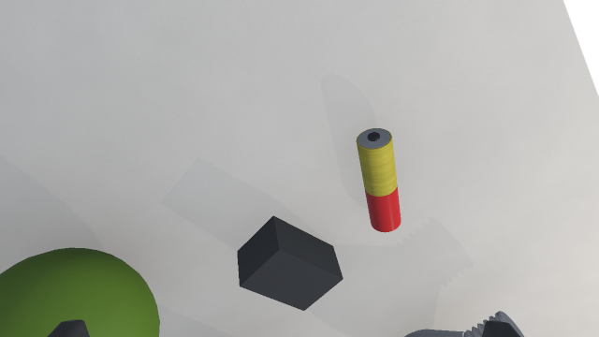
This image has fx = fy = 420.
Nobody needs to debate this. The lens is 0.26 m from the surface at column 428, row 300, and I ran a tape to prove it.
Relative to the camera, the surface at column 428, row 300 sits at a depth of 0.26 m.
